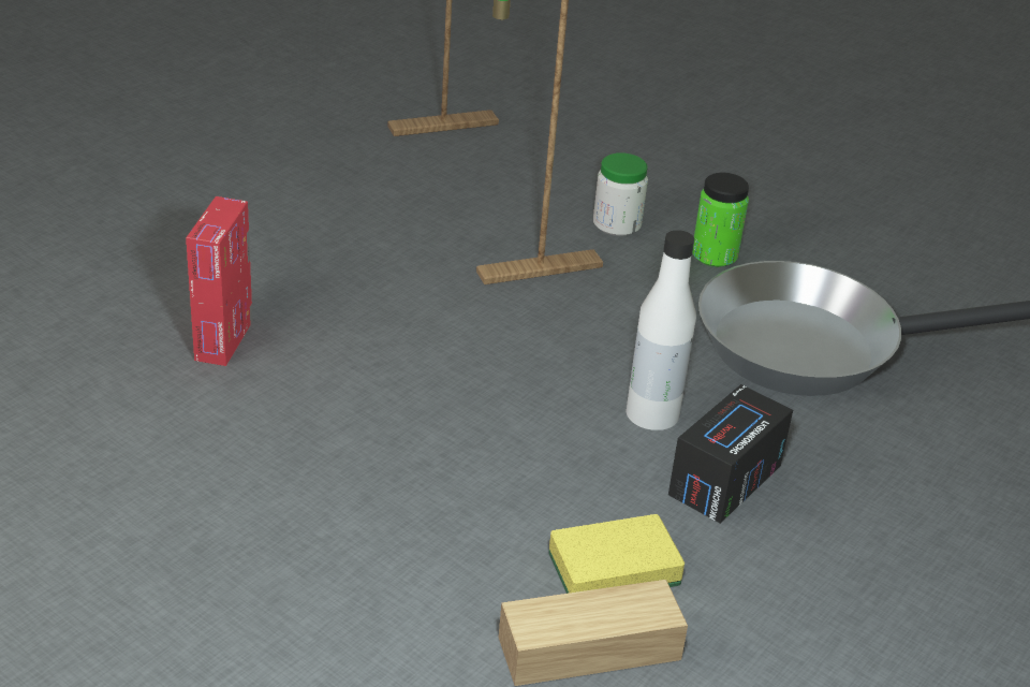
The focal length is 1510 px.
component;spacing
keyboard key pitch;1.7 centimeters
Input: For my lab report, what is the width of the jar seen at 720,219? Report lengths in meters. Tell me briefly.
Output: Approximately 0.06 metres.
